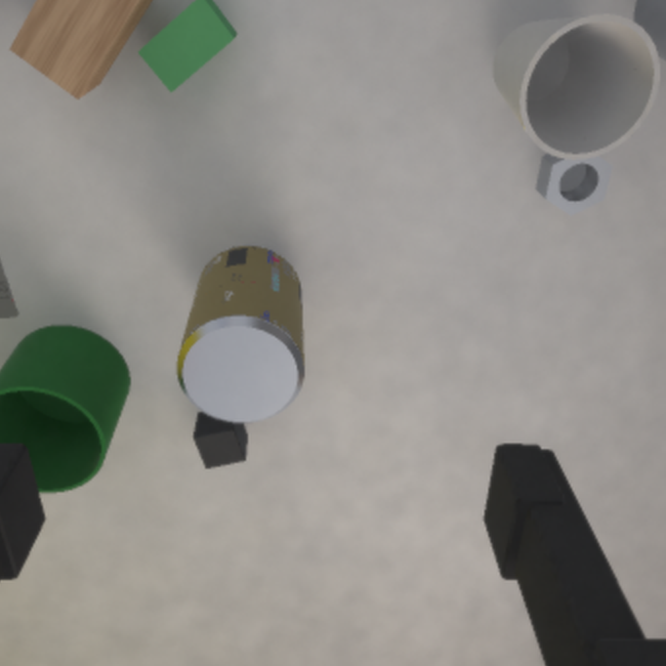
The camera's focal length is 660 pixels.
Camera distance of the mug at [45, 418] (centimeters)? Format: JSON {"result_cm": 50.9}
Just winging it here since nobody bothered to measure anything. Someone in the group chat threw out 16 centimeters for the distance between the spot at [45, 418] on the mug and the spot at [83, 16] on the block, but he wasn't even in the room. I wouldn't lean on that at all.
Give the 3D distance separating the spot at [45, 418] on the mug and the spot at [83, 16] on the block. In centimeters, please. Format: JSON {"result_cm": 30.4}
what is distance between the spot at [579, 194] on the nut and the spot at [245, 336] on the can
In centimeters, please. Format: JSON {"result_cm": 24.3}
